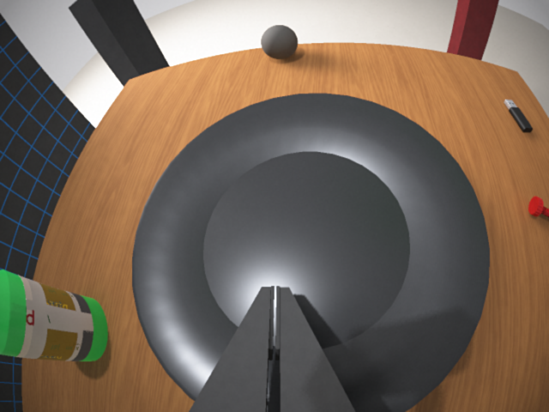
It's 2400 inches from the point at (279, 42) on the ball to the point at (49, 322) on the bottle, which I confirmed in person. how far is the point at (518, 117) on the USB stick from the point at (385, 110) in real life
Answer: The distance is about 6.2 inches.
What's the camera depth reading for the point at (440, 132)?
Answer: It's about 6.2 inches away.
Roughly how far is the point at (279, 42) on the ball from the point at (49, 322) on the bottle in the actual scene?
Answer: Roughly 11.6 inches. The 2400 inches figure must have the wrong number or unit.
